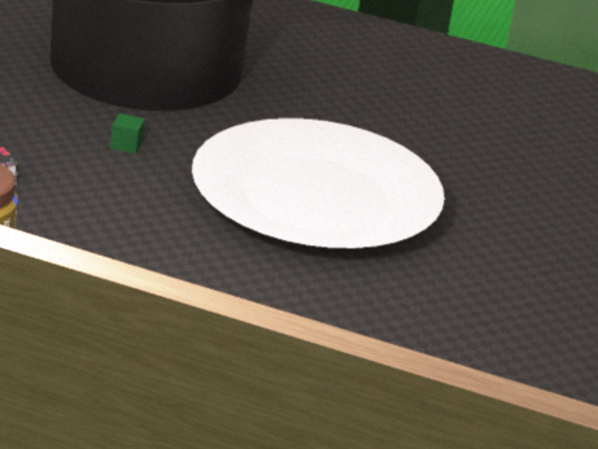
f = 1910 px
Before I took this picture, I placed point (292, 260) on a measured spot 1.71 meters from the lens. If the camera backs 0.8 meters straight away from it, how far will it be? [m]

2.51 meters

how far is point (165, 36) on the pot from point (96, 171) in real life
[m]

0.16 meters

